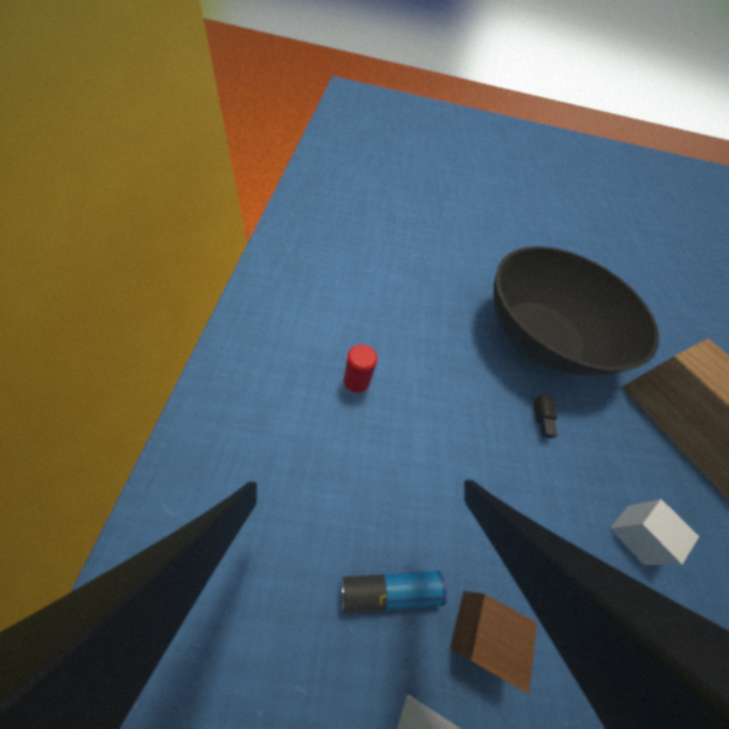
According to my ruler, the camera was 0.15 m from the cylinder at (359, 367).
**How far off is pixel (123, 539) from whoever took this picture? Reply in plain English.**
Pixel (123, 539) sits 0.12 m from the camera.

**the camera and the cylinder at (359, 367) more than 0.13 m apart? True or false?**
true

